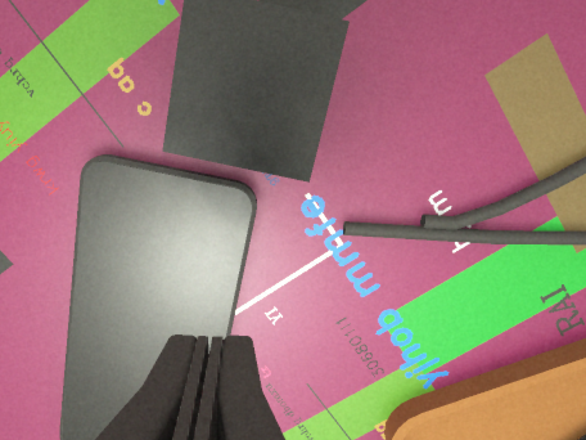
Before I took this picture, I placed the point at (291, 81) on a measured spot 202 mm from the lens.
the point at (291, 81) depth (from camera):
202 mm
